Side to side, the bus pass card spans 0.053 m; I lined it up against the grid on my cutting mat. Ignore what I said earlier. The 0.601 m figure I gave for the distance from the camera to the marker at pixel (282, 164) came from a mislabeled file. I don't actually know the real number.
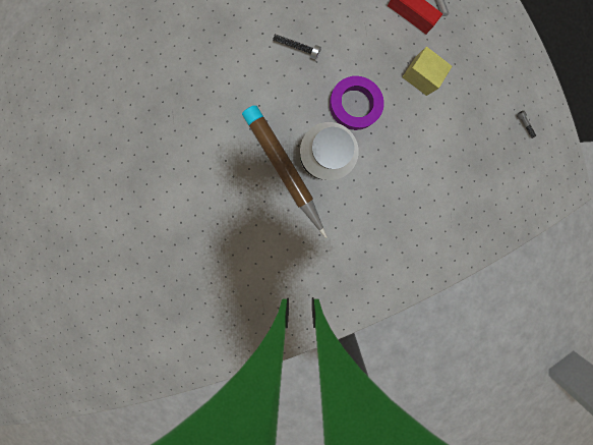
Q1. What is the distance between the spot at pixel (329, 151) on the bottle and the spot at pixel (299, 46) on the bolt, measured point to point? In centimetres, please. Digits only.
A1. 14.7

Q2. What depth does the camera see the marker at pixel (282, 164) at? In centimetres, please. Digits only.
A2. 30.7

